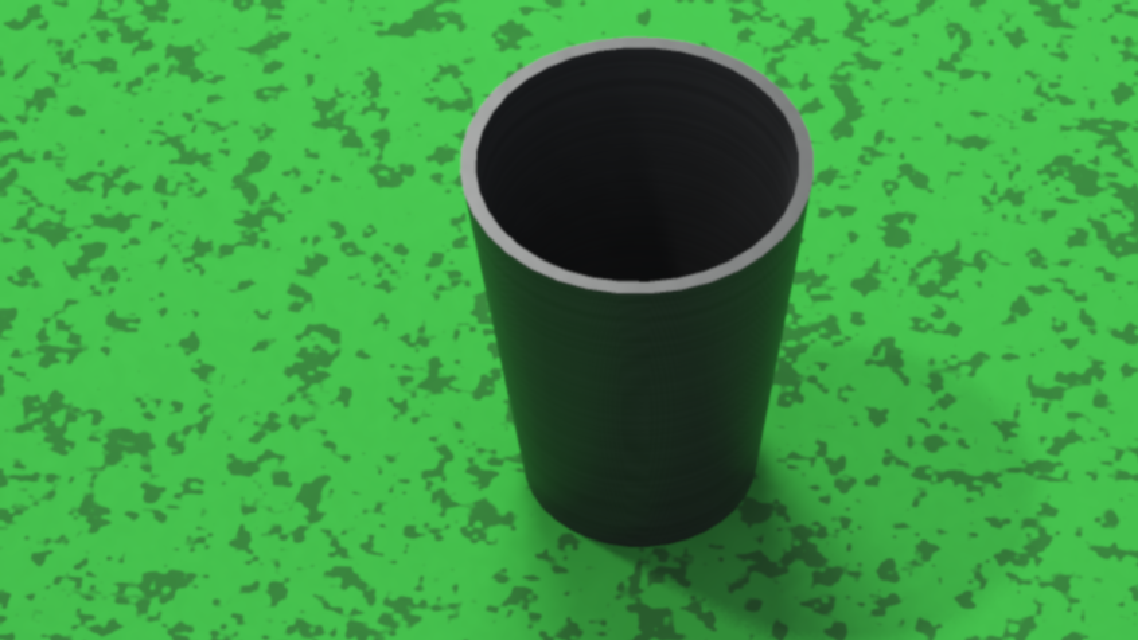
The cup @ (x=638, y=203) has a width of 0.06 m.
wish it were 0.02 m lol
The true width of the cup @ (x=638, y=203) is 0.06 m.
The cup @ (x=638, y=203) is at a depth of 1.2 m.
